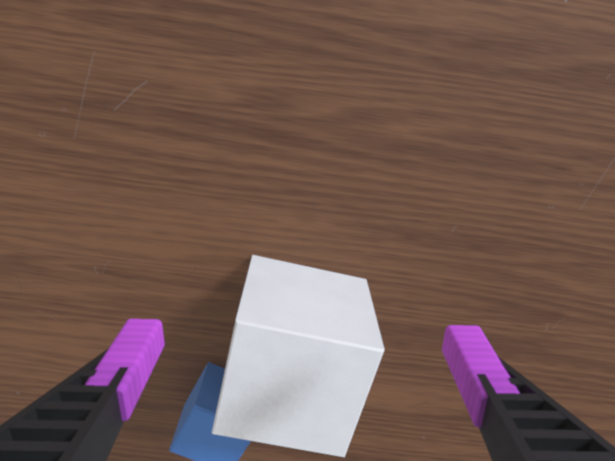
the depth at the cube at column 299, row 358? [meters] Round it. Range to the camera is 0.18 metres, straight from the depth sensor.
0.18 metres
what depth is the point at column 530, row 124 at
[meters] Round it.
Approximately 0.2 metres
